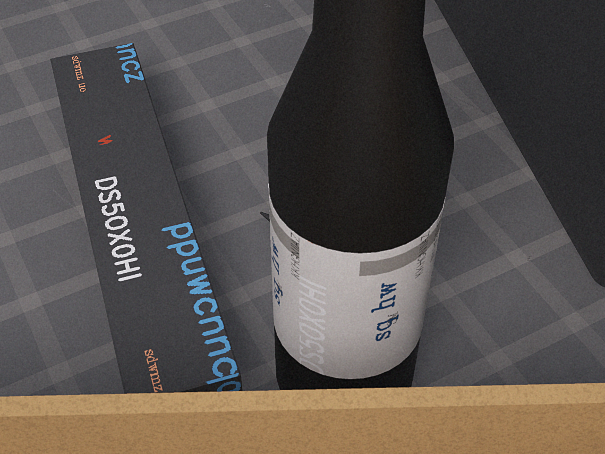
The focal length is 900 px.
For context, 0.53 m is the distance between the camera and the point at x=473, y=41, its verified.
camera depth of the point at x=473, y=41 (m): 0.53
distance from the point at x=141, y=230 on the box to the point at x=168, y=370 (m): 0.08
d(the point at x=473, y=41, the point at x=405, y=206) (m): 0.28
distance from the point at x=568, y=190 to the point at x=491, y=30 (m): 0.11
